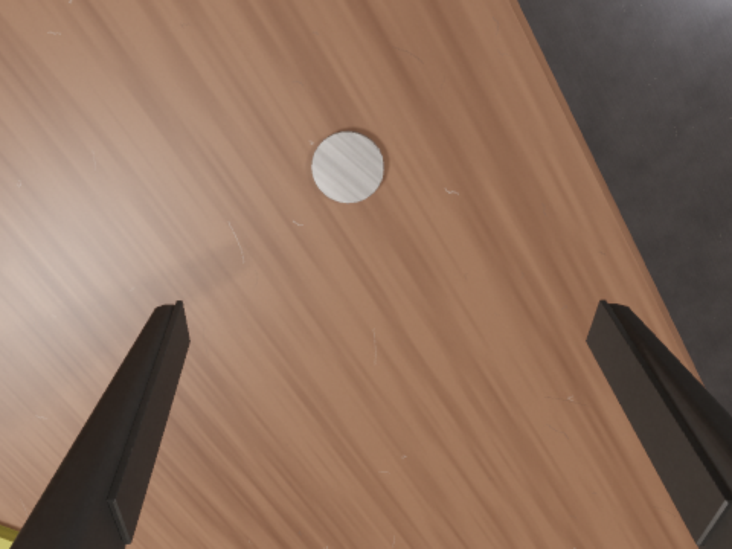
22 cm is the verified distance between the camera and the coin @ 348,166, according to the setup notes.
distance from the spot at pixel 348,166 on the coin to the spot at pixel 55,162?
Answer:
12.3 cm
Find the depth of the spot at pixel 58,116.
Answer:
22.2 cm
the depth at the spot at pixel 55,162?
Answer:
23.1 cm
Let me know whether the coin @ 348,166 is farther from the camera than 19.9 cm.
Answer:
yep
